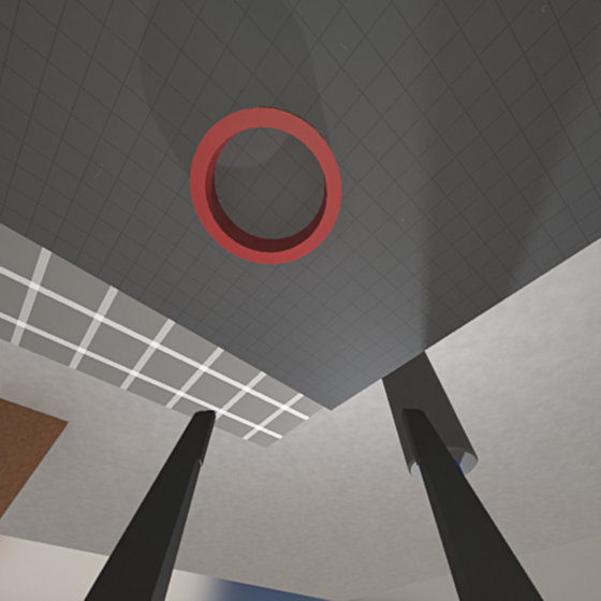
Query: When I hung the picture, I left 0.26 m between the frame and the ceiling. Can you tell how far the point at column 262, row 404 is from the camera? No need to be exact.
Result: roughly 0.34 m
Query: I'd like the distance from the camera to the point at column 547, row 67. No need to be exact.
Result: roughly 0.16 m
